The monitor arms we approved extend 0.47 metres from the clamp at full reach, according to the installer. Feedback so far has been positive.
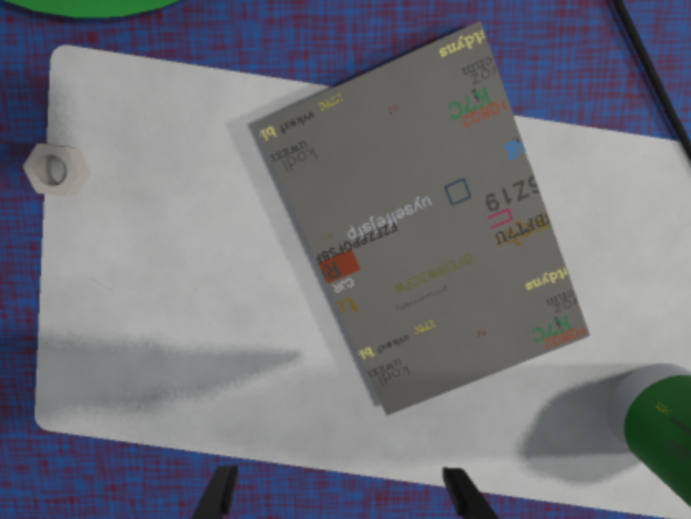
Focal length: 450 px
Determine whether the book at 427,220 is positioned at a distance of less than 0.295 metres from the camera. yep
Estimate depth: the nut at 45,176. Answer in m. 0.231 metres
